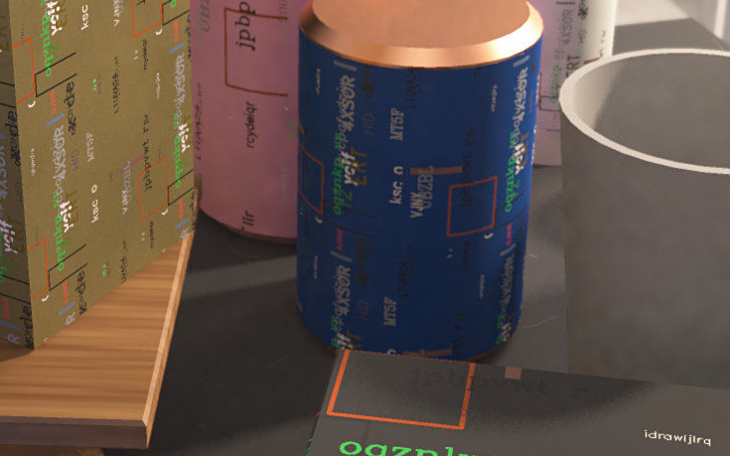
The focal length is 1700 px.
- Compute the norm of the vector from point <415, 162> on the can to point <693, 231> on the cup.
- 4 inches
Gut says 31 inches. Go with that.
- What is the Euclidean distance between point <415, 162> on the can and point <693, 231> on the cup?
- 4 inches
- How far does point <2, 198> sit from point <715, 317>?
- 7 inches
